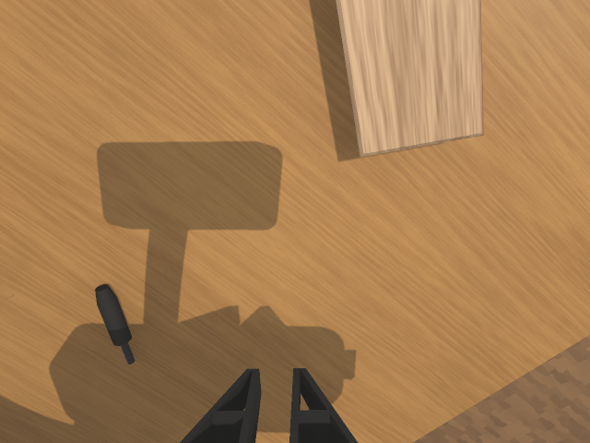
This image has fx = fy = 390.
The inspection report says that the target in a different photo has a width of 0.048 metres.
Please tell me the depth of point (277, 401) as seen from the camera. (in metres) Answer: 0.201 metres
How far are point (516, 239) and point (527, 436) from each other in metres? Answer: 1.549 metres
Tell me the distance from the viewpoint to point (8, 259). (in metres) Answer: 0.179 metres
